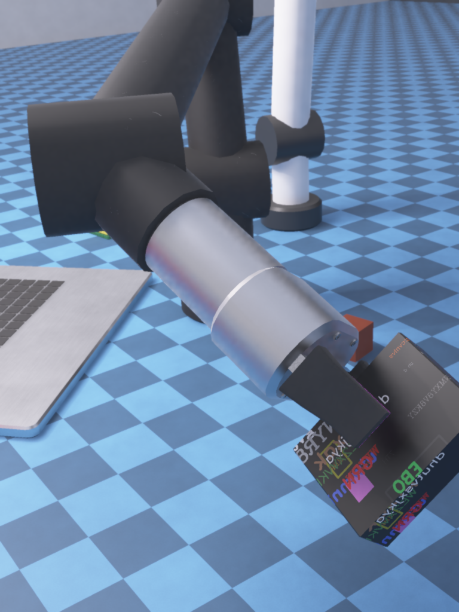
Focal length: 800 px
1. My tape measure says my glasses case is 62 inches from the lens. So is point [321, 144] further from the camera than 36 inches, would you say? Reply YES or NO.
YES
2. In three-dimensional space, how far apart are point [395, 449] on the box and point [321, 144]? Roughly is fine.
As the crow flies, point [395, 449] on the box to point [321, 144] is 30 inches.
